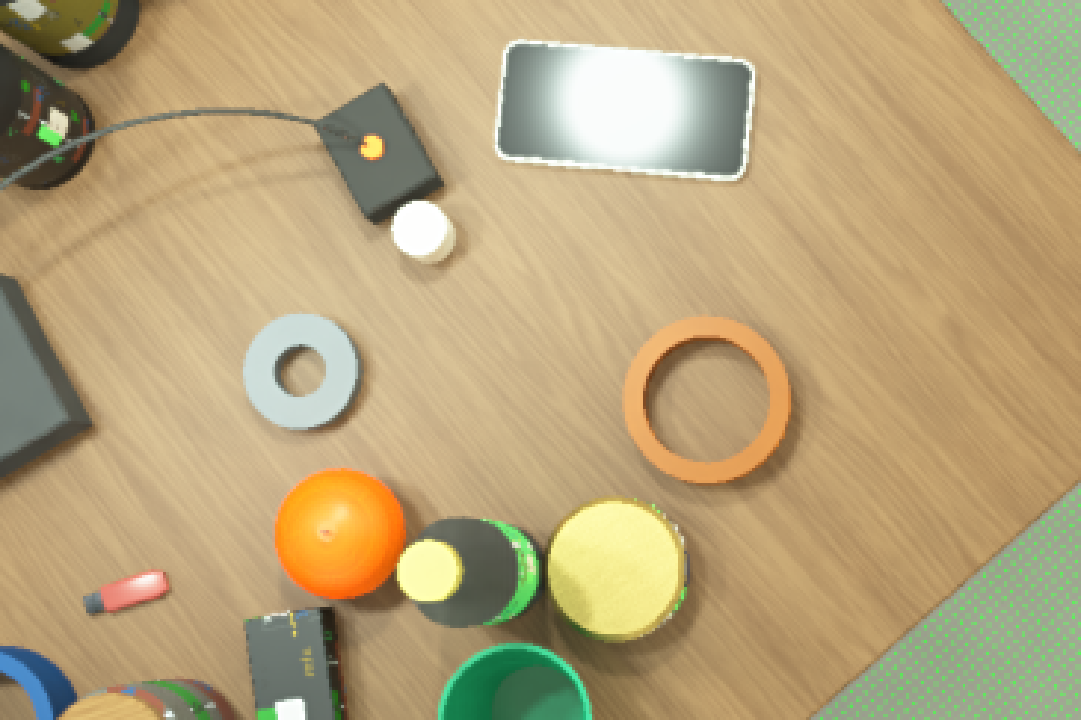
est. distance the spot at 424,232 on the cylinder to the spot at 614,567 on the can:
0.23 m.
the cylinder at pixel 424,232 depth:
1.31 m.
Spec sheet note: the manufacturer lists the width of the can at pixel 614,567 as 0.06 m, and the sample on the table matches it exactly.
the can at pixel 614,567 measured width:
0.06 m.
